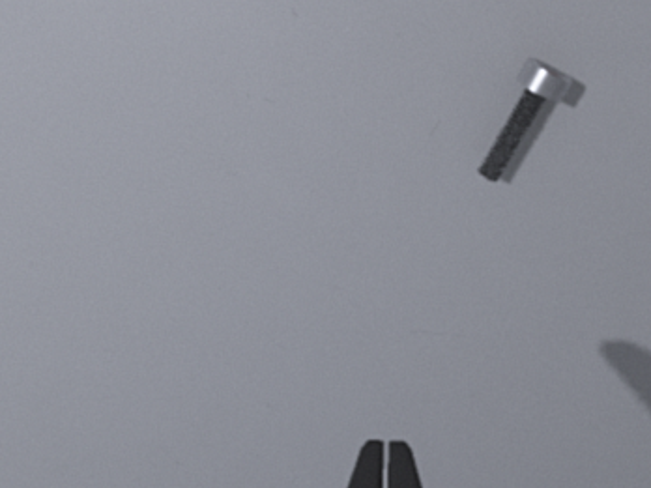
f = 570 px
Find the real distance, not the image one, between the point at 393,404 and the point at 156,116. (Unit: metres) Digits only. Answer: 0.149
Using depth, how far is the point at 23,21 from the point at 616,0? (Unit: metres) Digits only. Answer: 0.181
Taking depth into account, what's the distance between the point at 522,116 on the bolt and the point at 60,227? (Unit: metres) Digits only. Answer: 0.171
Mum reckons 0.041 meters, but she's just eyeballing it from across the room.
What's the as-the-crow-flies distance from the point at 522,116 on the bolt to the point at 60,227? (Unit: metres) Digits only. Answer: 0.171
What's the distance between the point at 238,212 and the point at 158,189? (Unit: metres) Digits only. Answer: 0.029
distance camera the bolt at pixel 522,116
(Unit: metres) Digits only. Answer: 0.169
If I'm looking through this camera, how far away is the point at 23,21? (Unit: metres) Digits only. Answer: 0.191
